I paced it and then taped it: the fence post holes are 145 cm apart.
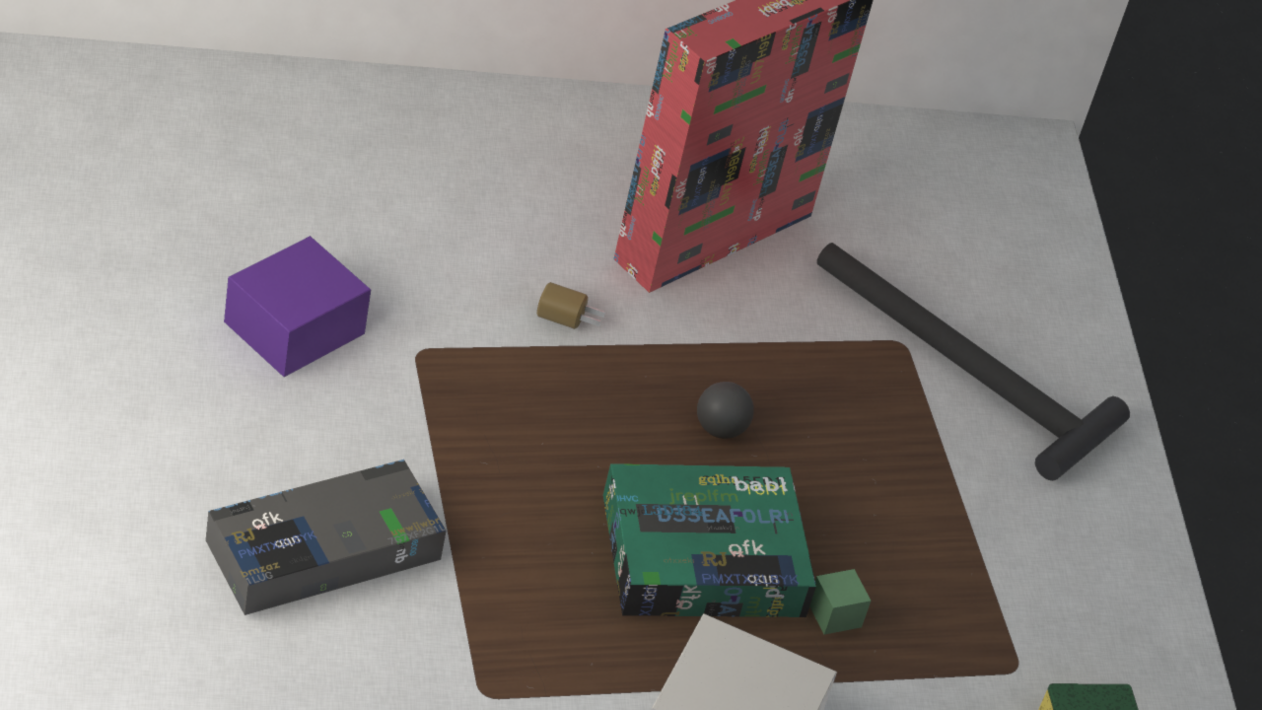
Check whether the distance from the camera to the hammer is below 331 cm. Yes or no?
yes
